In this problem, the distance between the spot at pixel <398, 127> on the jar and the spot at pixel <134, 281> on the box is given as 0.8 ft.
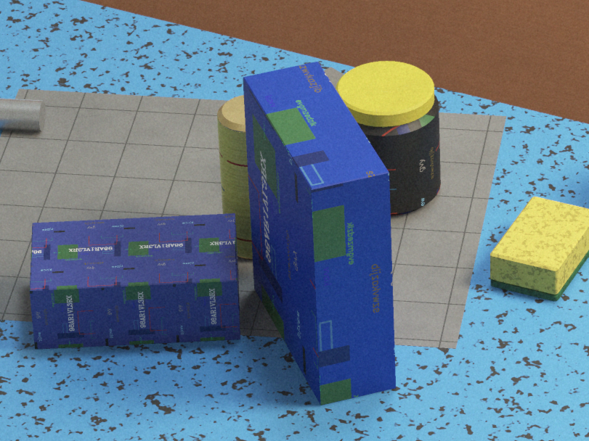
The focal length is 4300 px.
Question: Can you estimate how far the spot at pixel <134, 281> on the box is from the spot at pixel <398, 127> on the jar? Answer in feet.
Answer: 0.8

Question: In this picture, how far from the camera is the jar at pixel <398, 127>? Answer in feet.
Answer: 10.4

